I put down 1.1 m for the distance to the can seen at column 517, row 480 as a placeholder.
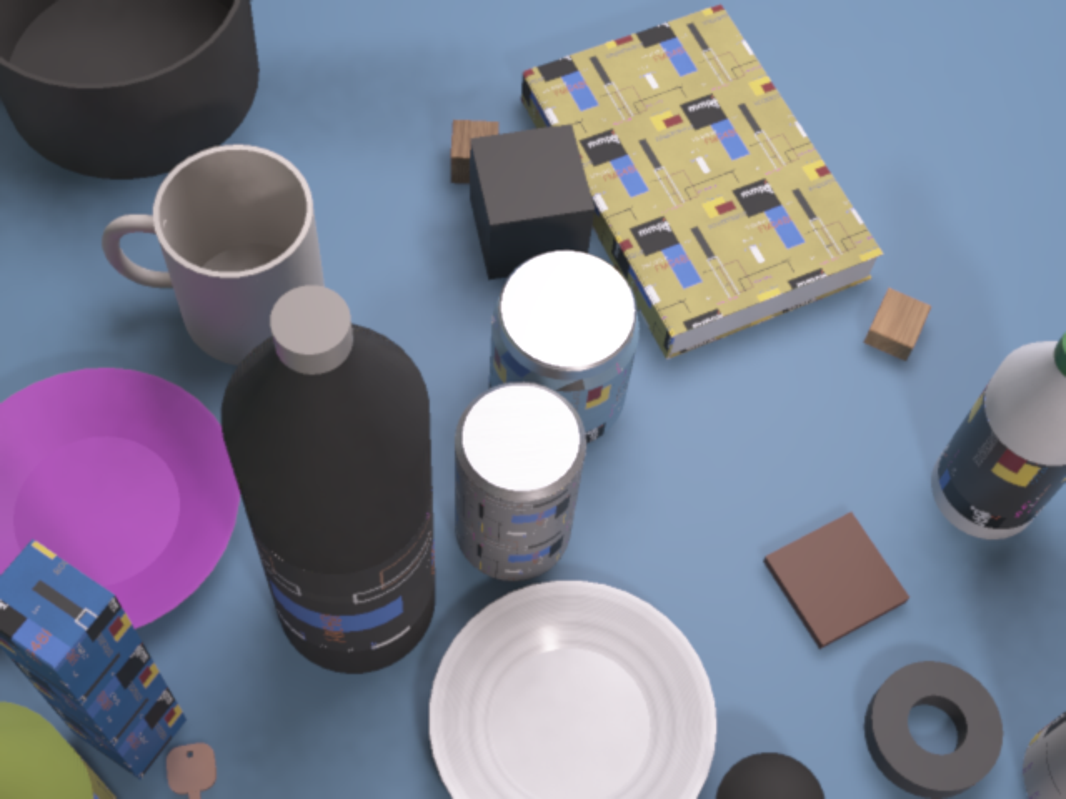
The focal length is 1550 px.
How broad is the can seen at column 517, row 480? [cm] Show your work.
Depth ≈ 78.1 cm
Endpoints: (455, 481), (578, 481)
Size in pixels = 578 - 455 = 123 px
Actual size = depth * size in pixels / focal length = 78.1 * 123 / 1550 = 6.2 cm
